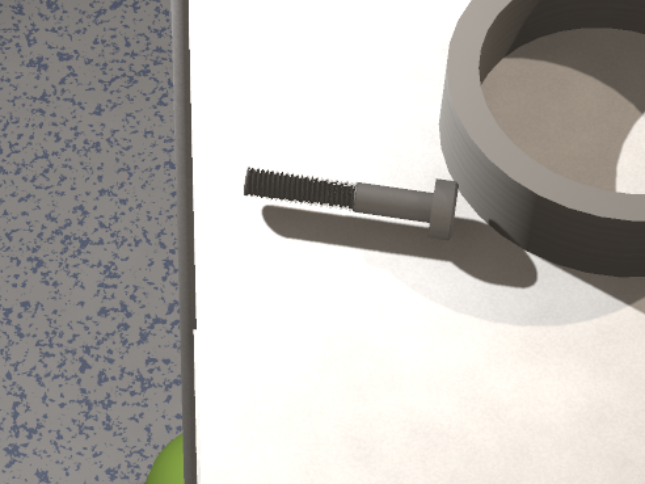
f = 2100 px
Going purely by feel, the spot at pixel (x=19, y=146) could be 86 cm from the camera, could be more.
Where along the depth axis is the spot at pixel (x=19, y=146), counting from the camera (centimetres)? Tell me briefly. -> Roughly 120.1 cm.
